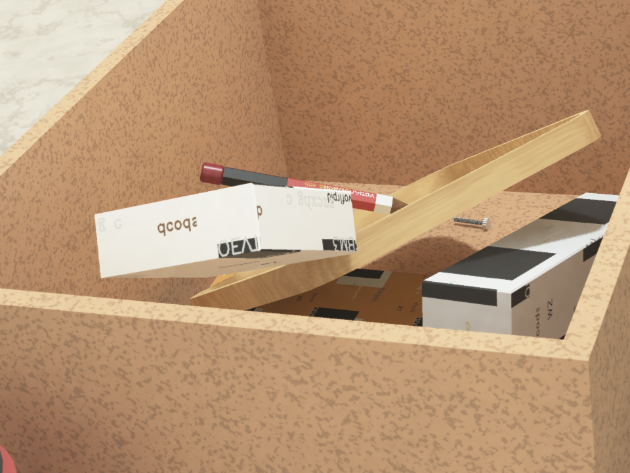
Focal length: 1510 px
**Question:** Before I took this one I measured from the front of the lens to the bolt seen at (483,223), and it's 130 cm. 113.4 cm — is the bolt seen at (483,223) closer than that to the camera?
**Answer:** no

